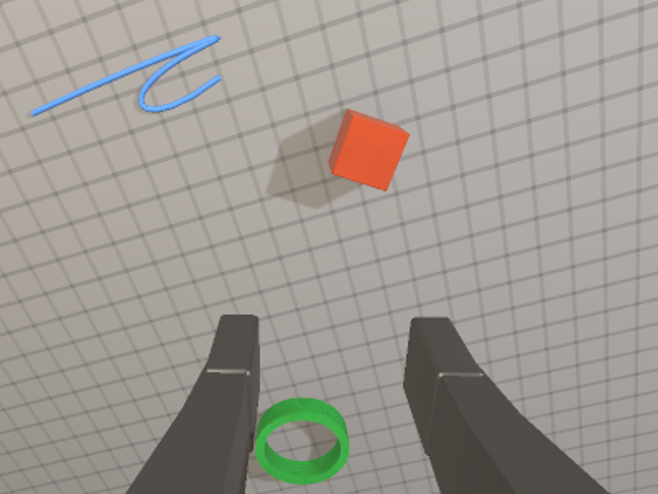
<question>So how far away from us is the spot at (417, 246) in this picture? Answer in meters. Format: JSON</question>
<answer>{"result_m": 0.431}</answer>
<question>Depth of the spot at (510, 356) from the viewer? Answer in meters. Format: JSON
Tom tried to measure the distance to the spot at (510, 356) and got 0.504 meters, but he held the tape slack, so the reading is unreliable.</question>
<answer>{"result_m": 0.479}</answer>
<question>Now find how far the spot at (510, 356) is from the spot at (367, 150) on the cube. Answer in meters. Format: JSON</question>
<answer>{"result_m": 0.254}</answer>
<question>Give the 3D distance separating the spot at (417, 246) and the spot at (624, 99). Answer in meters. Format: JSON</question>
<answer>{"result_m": 0.181}</answer>
